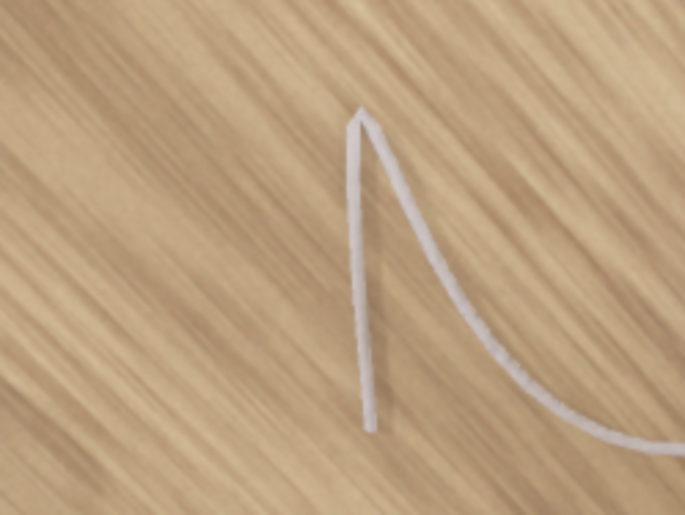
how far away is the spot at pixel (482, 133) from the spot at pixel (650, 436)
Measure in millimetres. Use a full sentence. The segment joining the spot at pixel (650, 436) and the spot at pixel (482, 133) has a length of 132 millimeters.
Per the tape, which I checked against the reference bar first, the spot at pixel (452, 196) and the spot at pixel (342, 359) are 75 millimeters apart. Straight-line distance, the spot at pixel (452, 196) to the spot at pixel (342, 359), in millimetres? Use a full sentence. From the spot at pixel (452, 196) to the spot at pixel (342, 359) it is 75 millimeters.
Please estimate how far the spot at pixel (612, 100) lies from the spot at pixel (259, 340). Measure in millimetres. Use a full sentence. The 3D distance between the spot at pixel (612, 100) and the spot at pixel (259, 340) comes to 155 millimeters.
